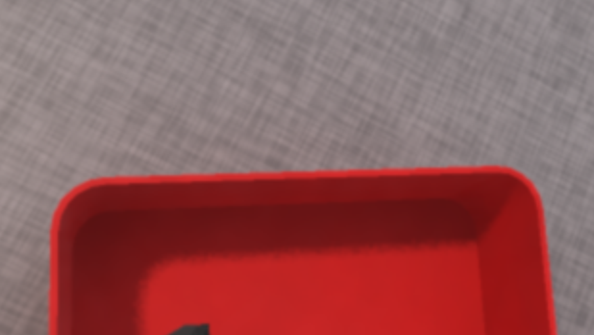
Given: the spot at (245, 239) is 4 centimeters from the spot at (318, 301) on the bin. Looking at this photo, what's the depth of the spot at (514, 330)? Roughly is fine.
38 centimeters
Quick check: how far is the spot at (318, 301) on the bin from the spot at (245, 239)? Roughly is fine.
4 centimeters
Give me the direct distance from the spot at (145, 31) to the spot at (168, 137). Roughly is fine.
5 centimeters
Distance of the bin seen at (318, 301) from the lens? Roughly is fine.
40 centimeters
